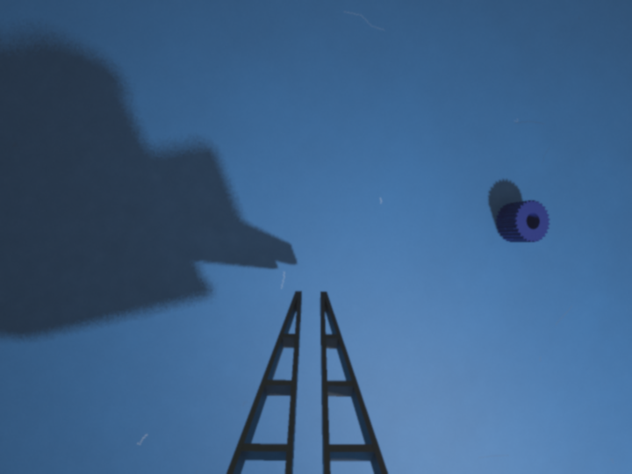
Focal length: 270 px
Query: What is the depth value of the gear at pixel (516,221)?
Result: 151 mm
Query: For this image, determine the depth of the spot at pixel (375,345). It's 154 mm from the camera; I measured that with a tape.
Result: 154 mm
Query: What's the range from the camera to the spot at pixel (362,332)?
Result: 153 mm
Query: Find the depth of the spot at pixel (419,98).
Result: 162 mm
